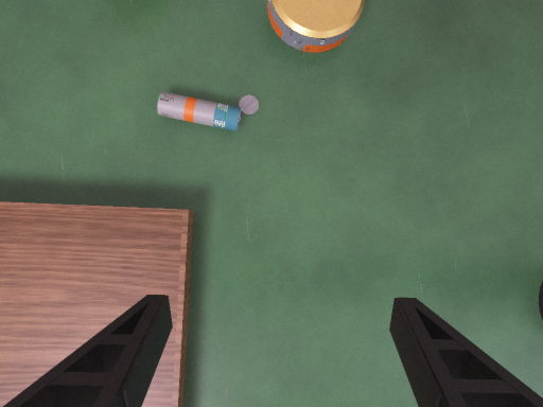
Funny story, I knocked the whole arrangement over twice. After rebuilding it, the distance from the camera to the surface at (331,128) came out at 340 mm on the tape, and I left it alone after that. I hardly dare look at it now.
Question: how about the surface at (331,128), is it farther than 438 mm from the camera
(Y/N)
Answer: N

